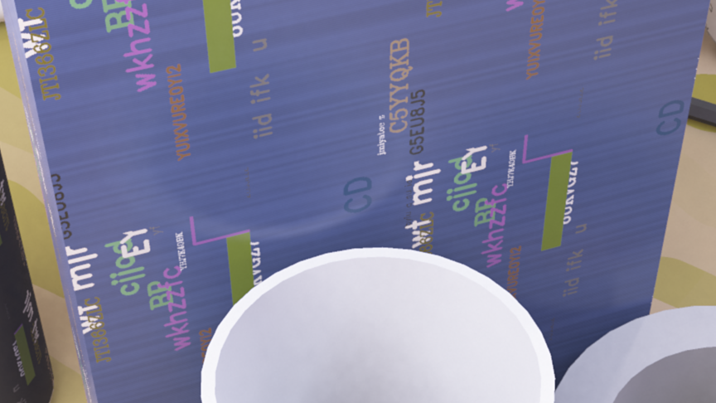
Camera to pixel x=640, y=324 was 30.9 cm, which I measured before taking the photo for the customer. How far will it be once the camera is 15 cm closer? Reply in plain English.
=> That comes to 15.9 cm.
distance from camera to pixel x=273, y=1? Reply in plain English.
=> It's 22.6 cm away.
